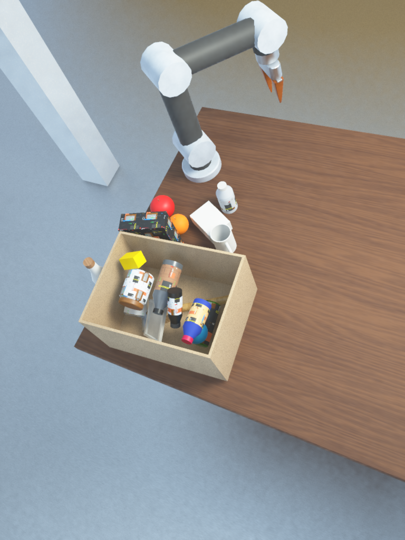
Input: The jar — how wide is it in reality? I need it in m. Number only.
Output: 0.08
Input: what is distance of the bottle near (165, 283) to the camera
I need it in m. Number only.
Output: 1.47
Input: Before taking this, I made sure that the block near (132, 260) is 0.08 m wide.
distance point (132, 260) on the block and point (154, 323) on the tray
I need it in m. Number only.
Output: 0.23
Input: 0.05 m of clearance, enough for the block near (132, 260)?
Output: no
